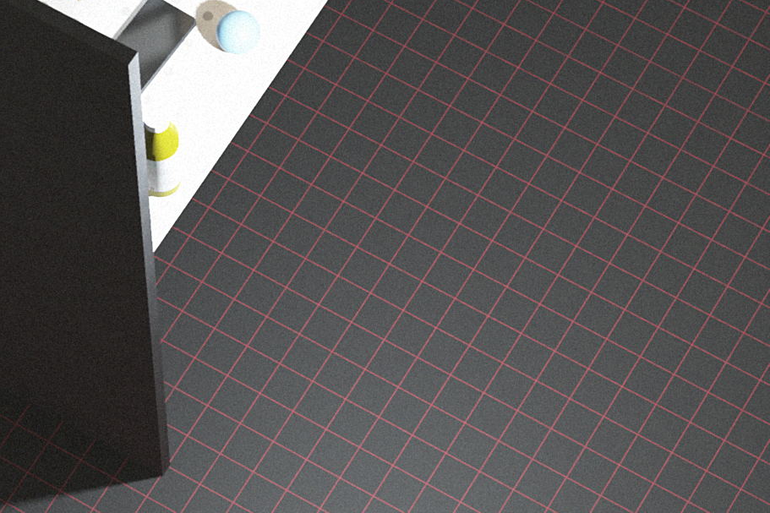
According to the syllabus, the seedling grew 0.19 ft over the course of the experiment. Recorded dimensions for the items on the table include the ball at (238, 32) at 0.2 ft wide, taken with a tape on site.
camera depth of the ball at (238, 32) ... 16.3 ft
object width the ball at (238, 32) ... 0.2 ft
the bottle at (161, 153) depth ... 15.8 ft
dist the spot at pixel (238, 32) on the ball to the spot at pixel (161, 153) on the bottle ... 0.8 ft
